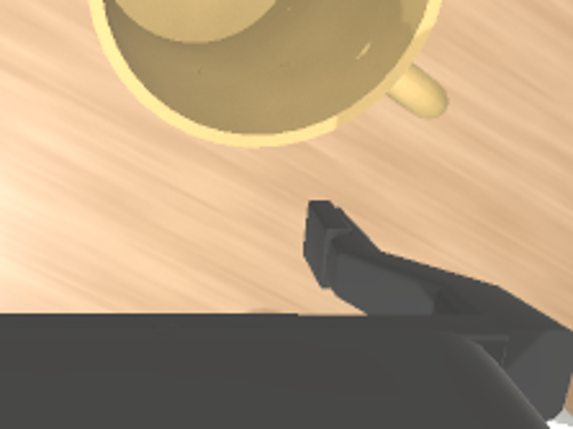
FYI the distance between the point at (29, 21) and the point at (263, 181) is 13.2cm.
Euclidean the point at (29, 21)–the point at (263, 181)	13.2cm
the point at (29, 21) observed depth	27.2cm
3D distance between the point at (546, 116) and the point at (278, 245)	14.1cm
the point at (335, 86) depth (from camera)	20.4cm
